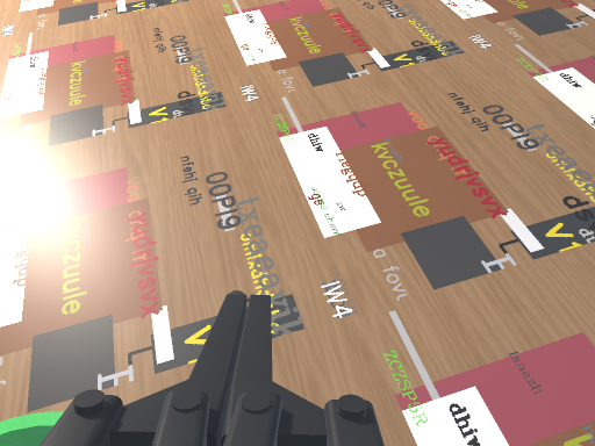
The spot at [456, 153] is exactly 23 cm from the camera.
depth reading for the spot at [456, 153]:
23 cm
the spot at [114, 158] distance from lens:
24.4 cm
